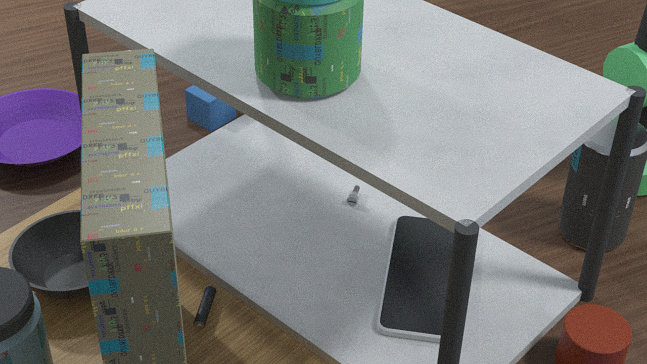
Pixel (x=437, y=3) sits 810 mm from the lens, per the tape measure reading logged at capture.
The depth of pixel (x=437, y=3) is 810 mm.
